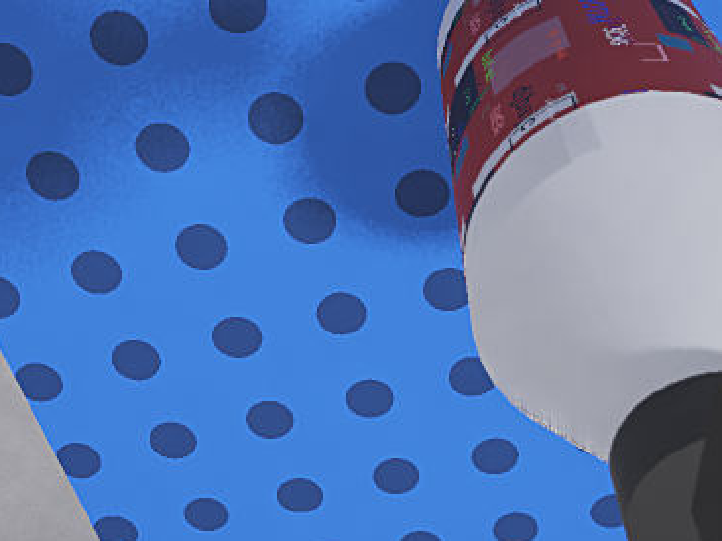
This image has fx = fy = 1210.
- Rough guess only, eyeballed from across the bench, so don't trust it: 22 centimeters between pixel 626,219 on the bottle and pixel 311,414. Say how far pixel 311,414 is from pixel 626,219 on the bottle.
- I'd say 20.3 centimeters.
